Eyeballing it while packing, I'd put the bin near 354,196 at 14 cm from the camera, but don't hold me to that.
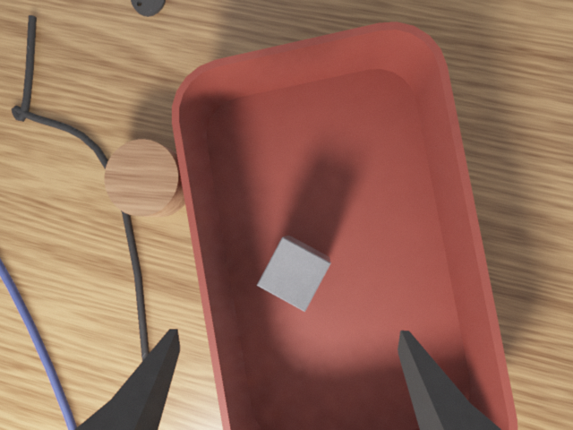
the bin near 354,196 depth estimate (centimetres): 29.7
